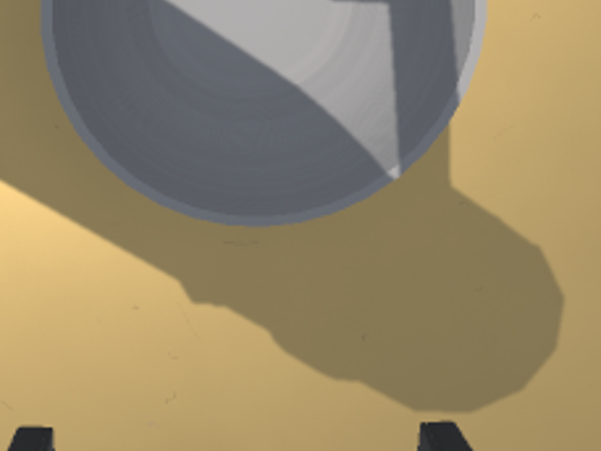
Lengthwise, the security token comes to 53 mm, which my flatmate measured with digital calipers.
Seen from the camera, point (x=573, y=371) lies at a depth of 329 mm.
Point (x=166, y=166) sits 246 mm from the camera.
